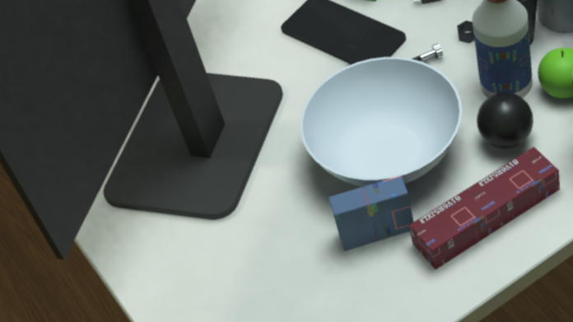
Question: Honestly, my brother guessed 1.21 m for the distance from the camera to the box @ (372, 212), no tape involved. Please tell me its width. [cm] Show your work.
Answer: Distance ~ 136.8 cm
Endpoints: (336, 224), (409, 202)
Apparent span = sqrt((409 - 336)**2 + (224 - 202)**2) = 76 px
Focal length ~ 1240 px
Real span = distance * apparent span / focal length = 136.8 * 76 / 1240 = 8.4 cm
